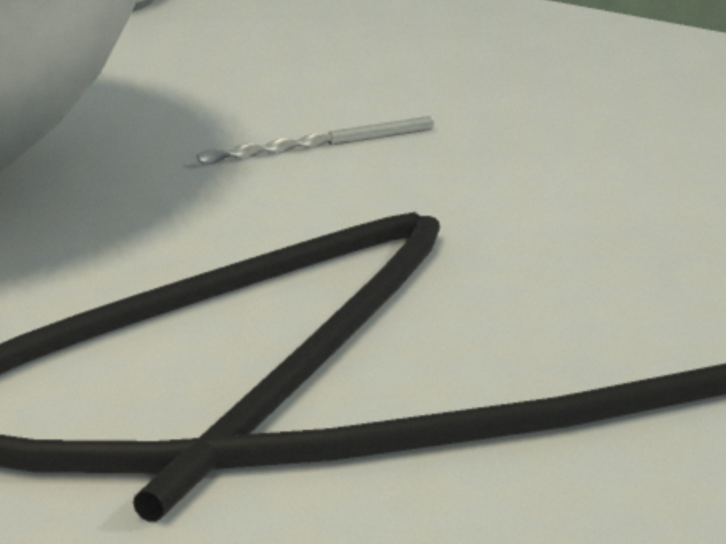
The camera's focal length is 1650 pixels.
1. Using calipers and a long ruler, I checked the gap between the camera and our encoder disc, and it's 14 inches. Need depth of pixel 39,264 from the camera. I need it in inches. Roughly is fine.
13 inches
